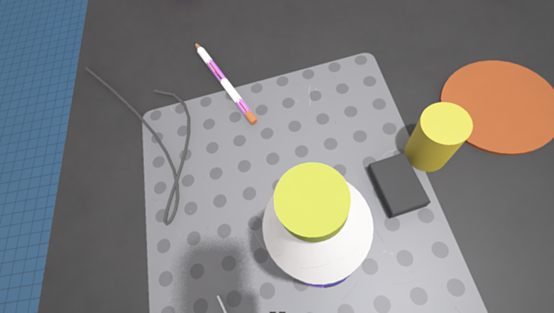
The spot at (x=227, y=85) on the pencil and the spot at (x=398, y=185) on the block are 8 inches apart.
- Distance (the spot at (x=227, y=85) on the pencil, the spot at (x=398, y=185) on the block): 8 inches
